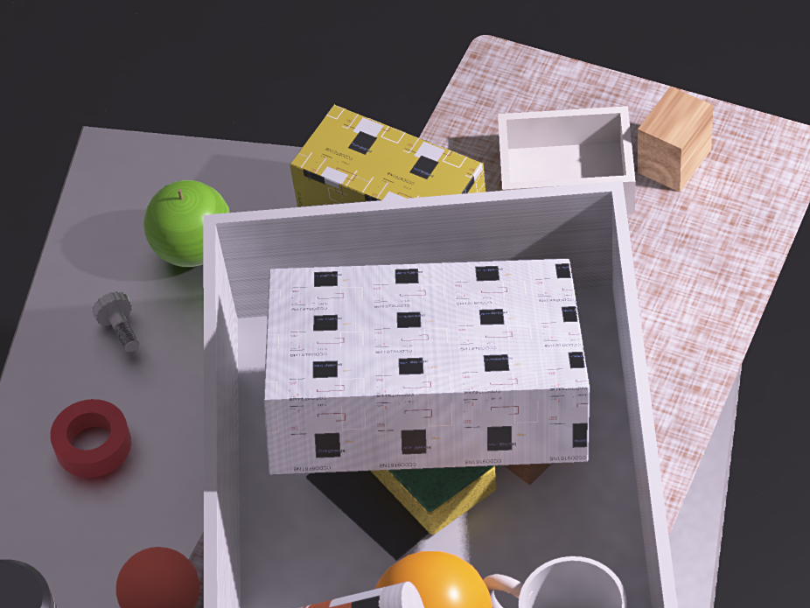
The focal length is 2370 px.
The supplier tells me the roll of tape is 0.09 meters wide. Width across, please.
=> It's 0.09 meters.
